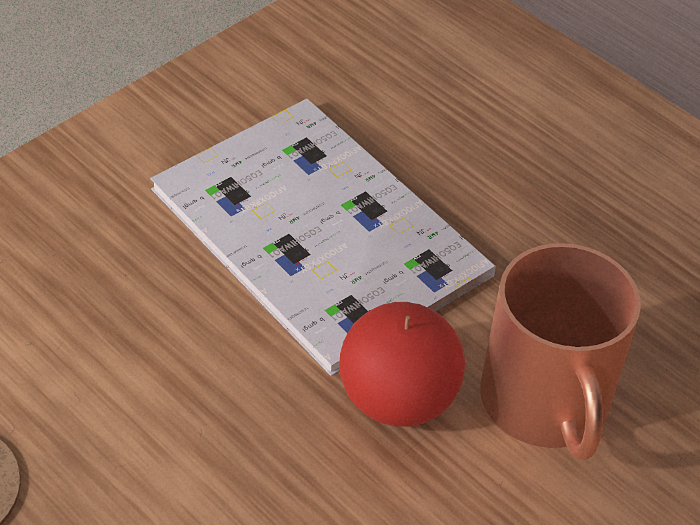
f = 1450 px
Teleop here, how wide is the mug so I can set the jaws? 8.1 cm.
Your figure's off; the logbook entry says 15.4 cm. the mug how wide 15.4 cm.
